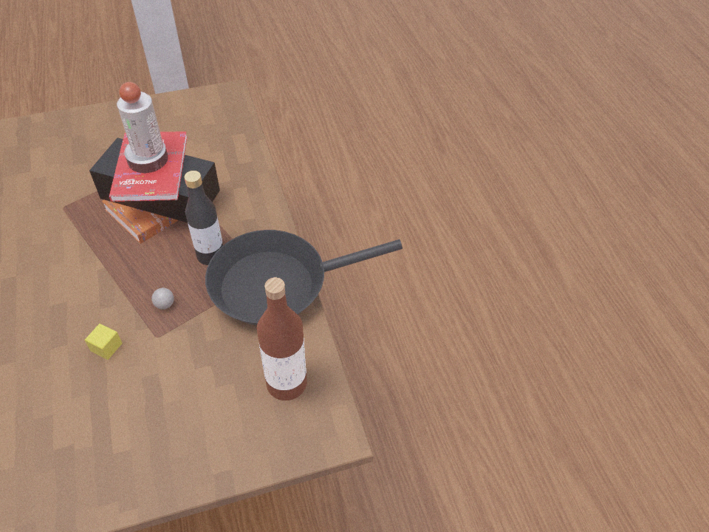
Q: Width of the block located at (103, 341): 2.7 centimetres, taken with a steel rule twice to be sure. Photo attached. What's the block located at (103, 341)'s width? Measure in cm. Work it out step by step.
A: True size = 2.7 cm (given)
Answer: 2.7 cm
